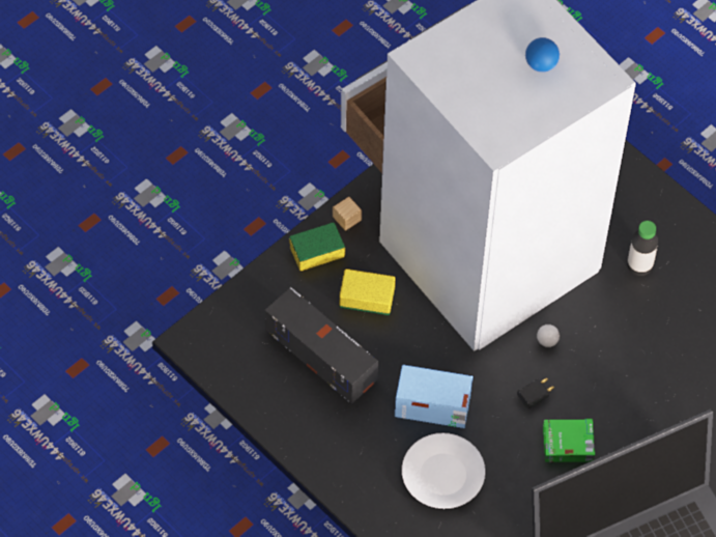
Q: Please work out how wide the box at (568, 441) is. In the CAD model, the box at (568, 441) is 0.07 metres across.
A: 0.07 metres.
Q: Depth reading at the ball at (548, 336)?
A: Around 3.74 metres.
